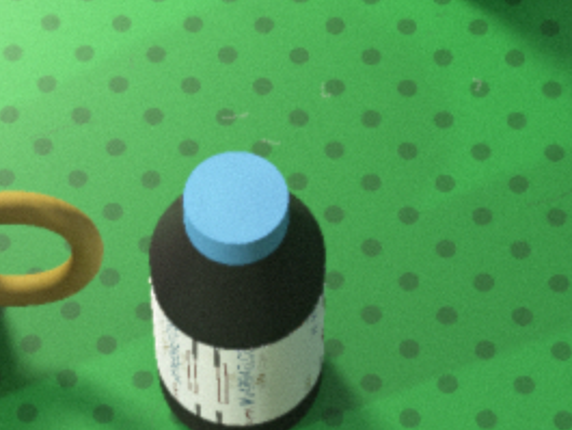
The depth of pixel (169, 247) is 895 millimeters.
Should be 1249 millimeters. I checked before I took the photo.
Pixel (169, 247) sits 1249 millimeters from the camera.
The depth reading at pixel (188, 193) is 1222 millimeters.
